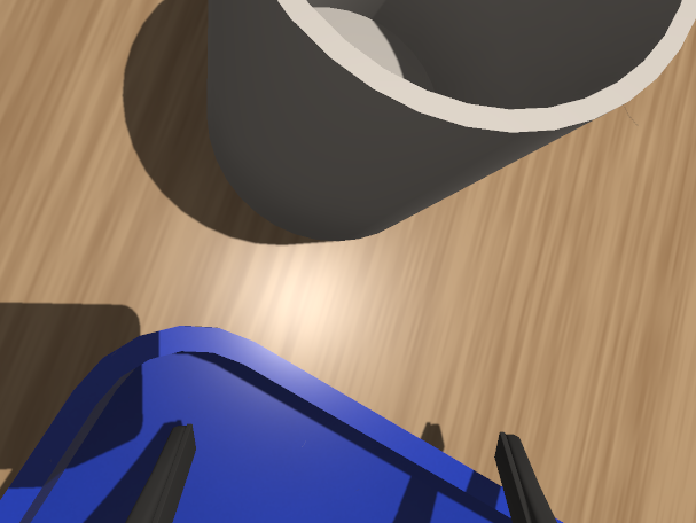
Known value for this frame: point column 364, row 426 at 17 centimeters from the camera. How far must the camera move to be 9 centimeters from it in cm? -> That would be 8 centimeters.
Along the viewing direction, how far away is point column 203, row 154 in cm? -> The camera is 20.8 centimeters from point column 203, row 154.
